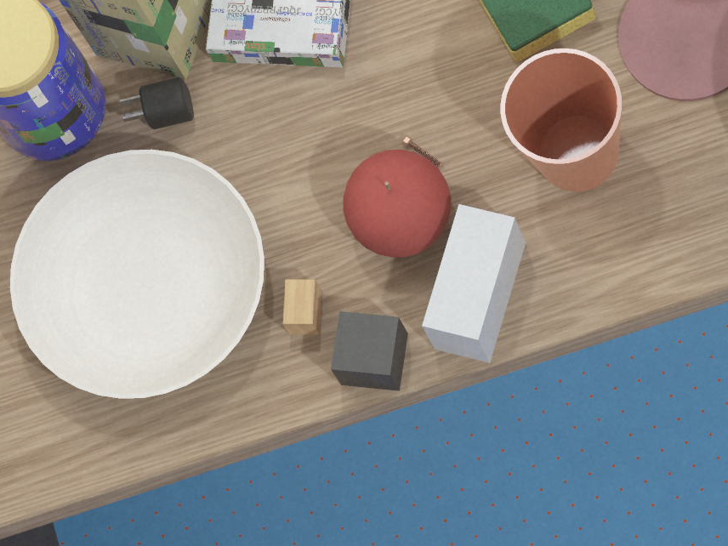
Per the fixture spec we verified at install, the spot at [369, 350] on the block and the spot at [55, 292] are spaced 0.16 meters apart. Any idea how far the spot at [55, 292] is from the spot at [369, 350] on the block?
0.16 meters
